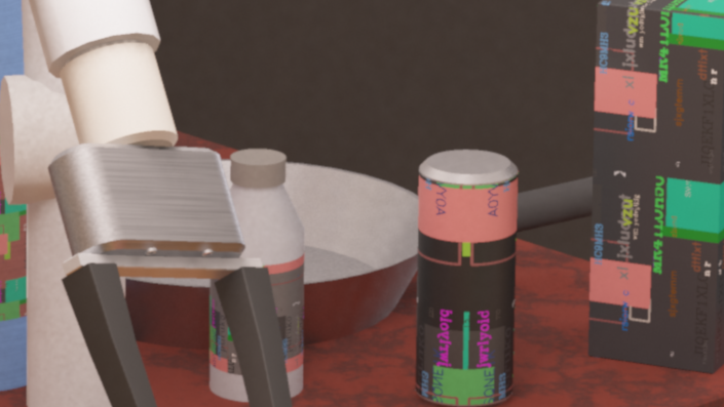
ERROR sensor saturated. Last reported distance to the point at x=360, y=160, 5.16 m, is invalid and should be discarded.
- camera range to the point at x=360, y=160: 3.83 m
